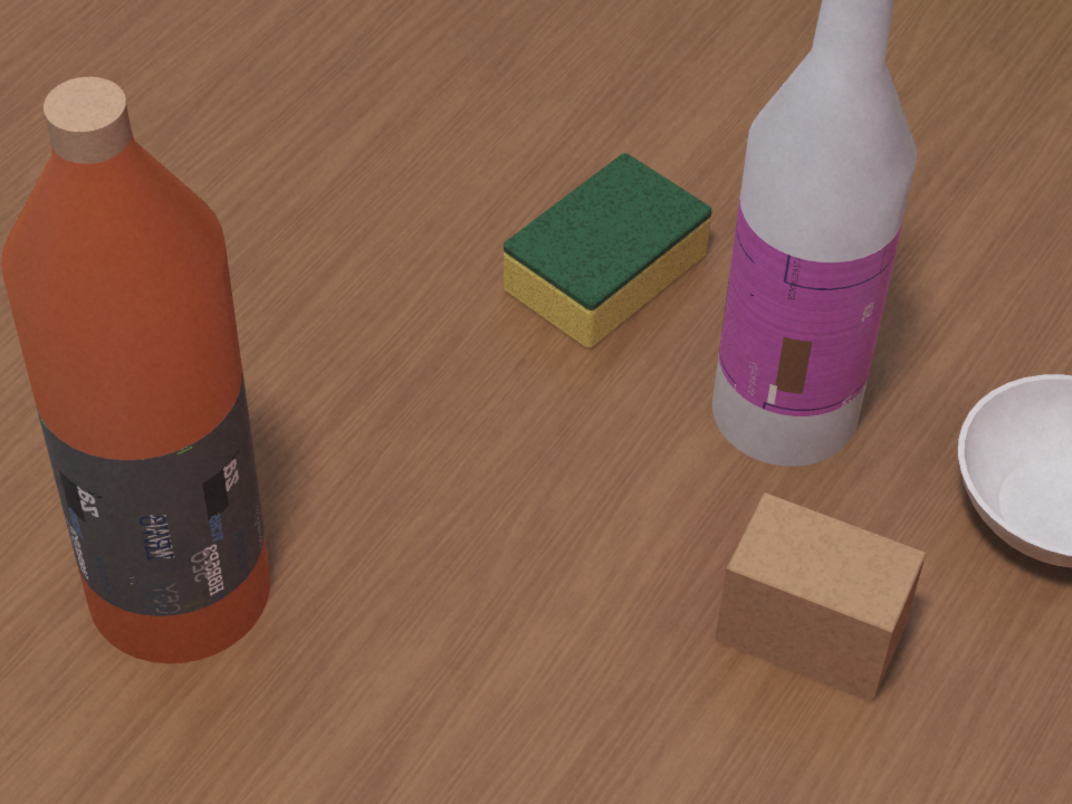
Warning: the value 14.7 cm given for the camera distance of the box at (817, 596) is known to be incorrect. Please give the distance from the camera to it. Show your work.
Physical size ≈ 8.3 cm
Edge pixels: (730, 560), (904, 629)
Size in the image = √((904 - 730)² + (629 - 560)²) = 187 px
Focal length ≈ 2070 px
Distance = focal length × physical size / size in the image = 2070 × 8.3 / 187 = 91.9 cm
